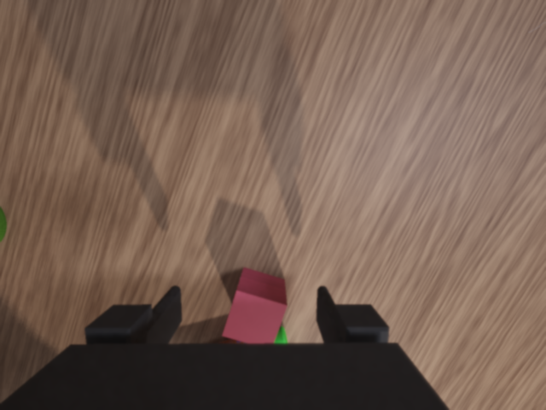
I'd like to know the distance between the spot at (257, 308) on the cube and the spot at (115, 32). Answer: 17.8 cm.
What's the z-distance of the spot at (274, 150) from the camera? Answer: 13.8 cm.
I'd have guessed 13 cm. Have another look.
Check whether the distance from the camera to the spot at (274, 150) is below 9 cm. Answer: No.
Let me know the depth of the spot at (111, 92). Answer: 13.3 cm.
